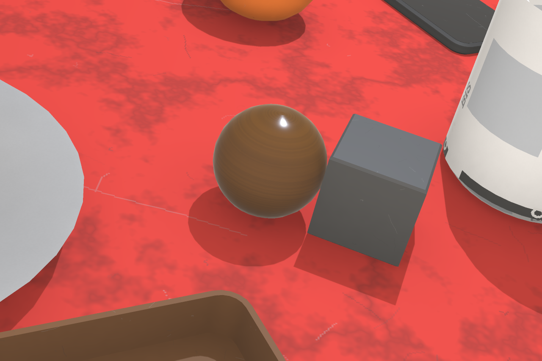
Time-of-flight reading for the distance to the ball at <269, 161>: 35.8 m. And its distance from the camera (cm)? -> That 35.8 m doesn't fit this picture. I'd estimate 35.8 cm.
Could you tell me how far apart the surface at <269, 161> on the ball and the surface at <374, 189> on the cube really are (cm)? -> about 4.6 cm
